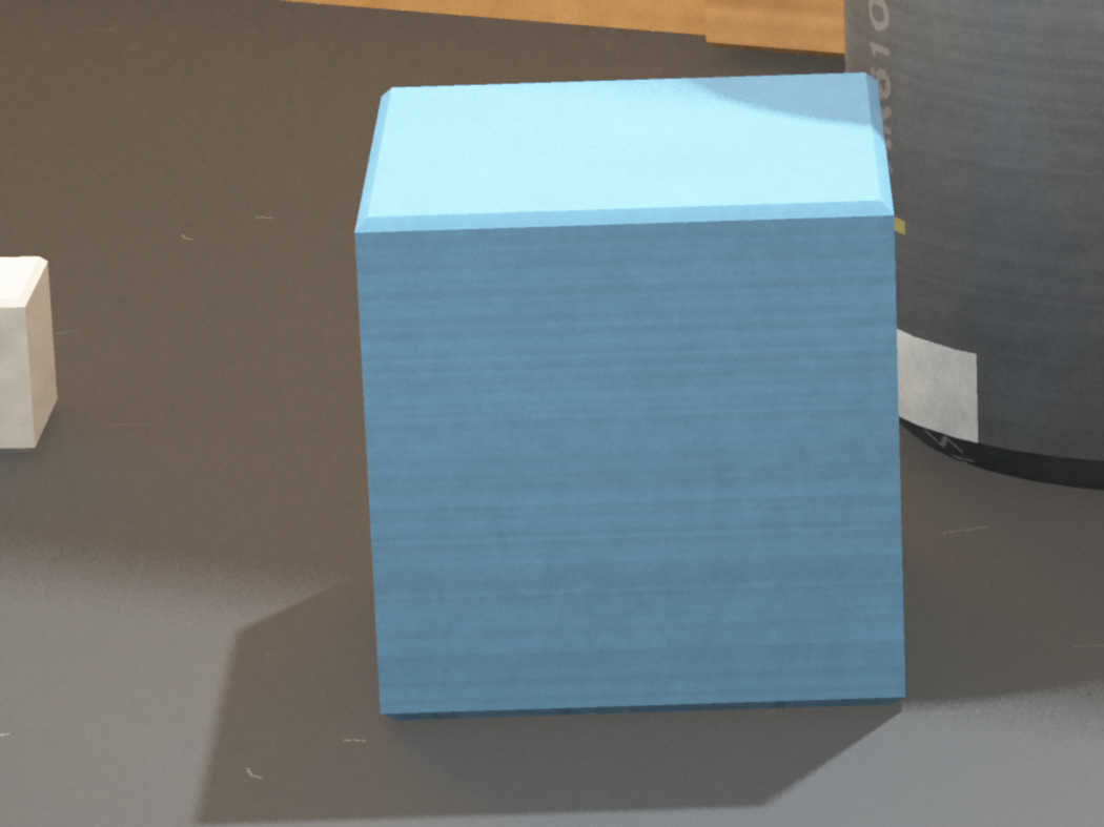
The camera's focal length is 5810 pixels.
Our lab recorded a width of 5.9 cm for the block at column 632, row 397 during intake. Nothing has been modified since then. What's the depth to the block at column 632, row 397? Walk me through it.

Actual size ≈ 5.9 cm (your figure)
Endpoints: (364, 405), (897, 387)
Apparent size = √((897 − 364)² + (405 − 387)²) = 533 px
Distance = focal length × actual size / apparent size = 5810 × 5.9 / 533 = 64.3 cm
